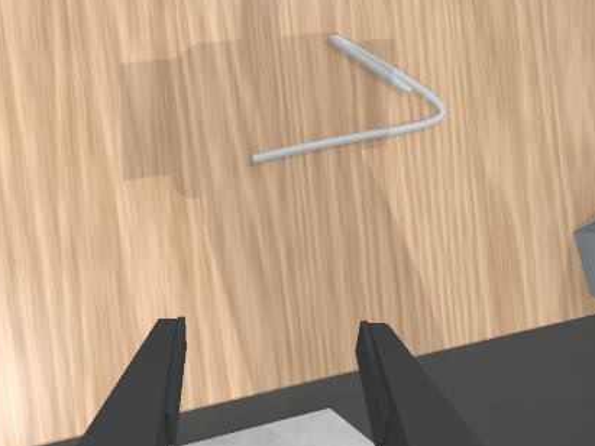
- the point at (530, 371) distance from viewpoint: 136 centimeters
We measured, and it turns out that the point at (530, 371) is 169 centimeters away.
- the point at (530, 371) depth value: 169 centimeters
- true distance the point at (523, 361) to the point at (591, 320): 26.5 centimeters
